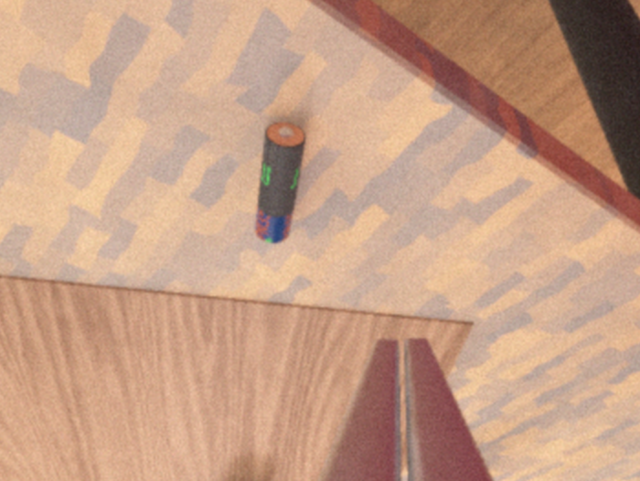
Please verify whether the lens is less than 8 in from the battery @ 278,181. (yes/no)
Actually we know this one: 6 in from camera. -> yes
